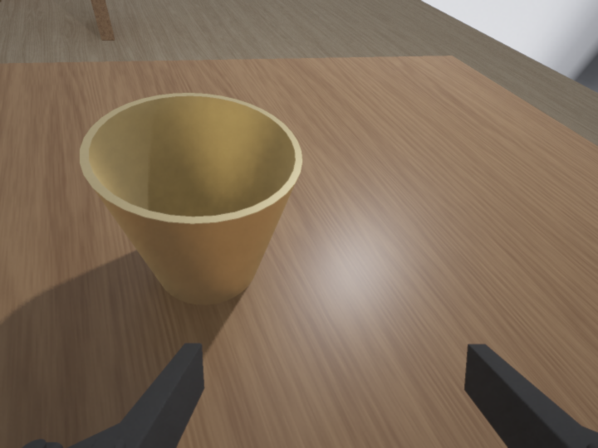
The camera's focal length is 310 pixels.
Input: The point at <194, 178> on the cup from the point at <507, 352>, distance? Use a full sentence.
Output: Between the point at <194, 178> on the cup and the point at <507, 352>, the distance is 218 millimeters.
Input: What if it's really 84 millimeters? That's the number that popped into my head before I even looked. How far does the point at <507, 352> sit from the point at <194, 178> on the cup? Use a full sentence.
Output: The segment joining the point at <194, 178> on the cup and the point at <507, 352> has a length of 218 millimeters.
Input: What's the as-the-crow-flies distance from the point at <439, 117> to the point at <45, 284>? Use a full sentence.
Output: The straight-line distance between the point at <439, 117> and the point at <45, 284> is 416 millimeters.
